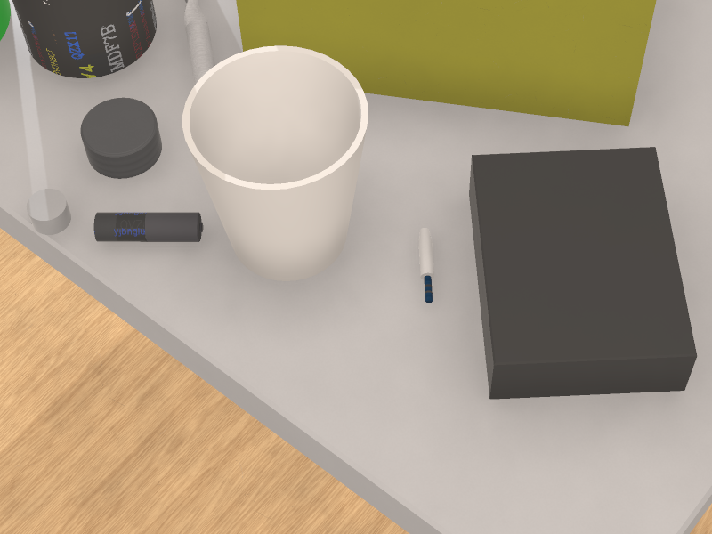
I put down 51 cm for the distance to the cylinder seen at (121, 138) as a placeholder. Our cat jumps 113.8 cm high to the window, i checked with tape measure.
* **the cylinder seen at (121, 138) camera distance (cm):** 68.1
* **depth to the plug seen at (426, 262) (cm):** 65.2
